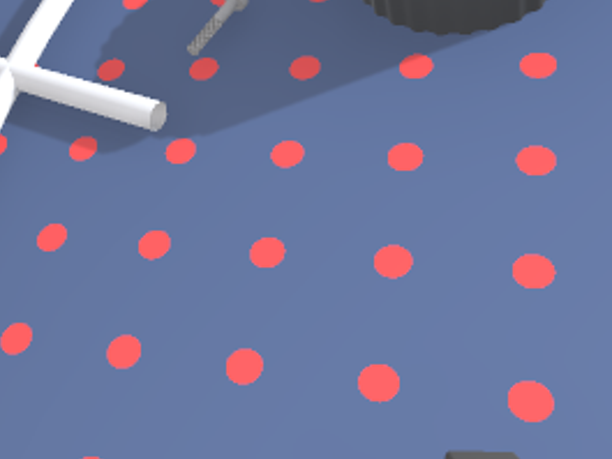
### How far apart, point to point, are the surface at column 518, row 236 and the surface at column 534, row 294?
about 1.2 cm

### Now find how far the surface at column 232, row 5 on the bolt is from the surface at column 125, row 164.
about 4.7 cm

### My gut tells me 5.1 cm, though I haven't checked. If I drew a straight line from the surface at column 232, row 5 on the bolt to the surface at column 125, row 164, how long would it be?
about 4.7 cm

